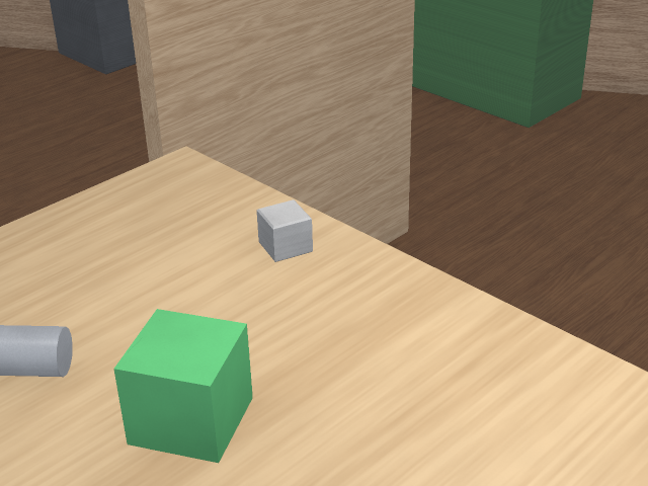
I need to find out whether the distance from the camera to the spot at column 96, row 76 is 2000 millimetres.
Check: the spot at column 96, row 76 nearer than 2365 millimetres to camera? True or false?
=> false
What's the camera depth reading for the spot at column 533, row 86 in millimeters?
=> 2441
